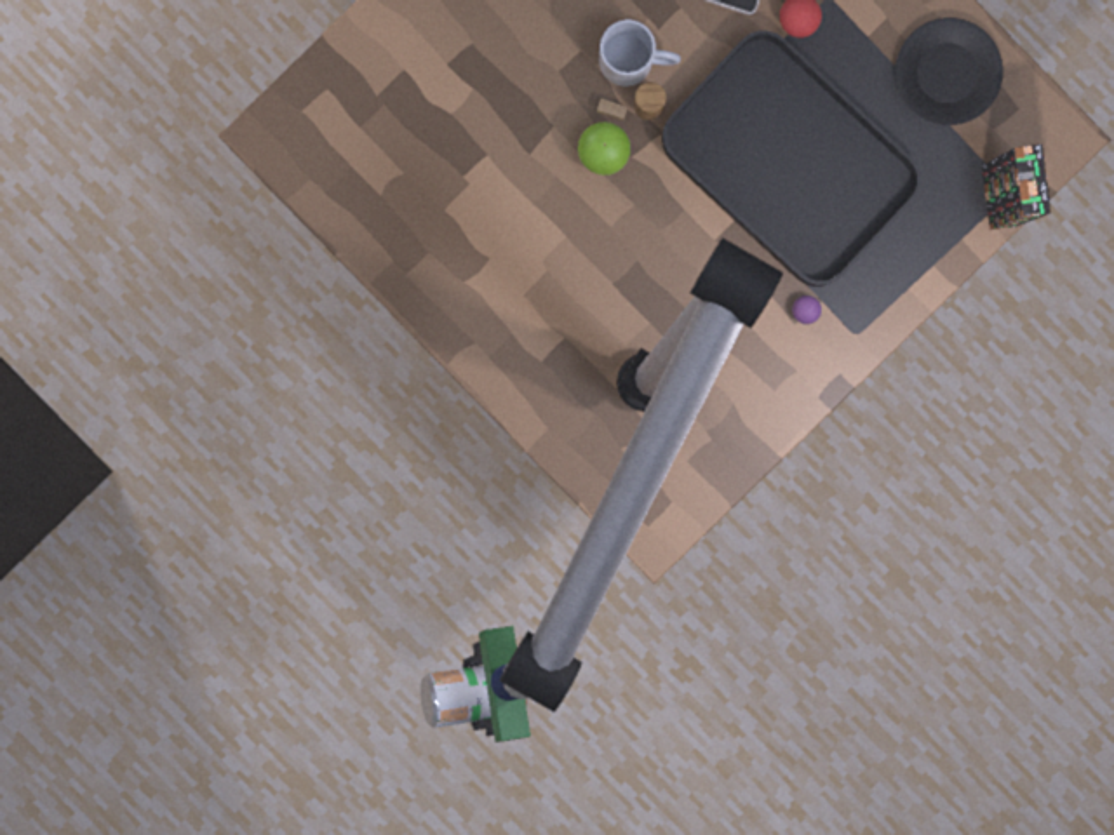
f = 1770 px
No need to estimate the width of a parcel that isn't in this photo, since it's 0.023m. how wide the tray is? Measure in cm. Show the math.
Depth ≈ 242.5 cm
Opposite edges: (705, 79), (876, 239)
Size in the image = sqrt((876 - 705)^2 + (239 - 79)^2) = 234 px
Real size = depth * size in the image / focal length = 242.5 * 234 / 1770 = 32.1 cm
